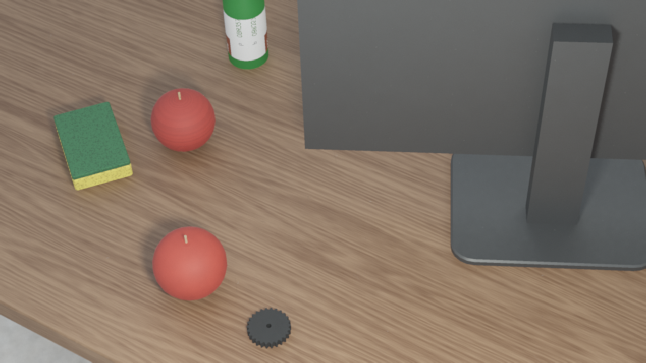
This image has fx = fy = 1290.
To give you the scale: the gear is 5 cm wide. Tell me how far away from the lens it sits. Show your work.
Physical size = 5.0 cm (as stated)
Edges: (247, 328), (290, 328)
Size in the image = 290 - 247 = 43 px
Distance from the camera = focal length * physical size / size in the image = 1290 * 5.0 / 43 = 150.0 cm
